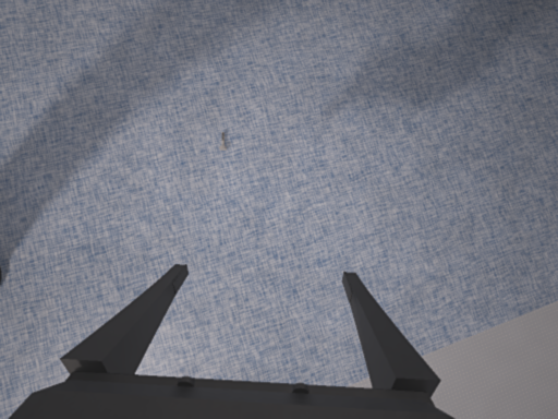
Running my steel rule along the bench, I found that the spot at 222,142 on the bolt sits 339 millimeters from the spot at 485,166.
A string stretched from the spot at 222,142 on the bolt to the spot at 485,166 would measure 339 millimeters.
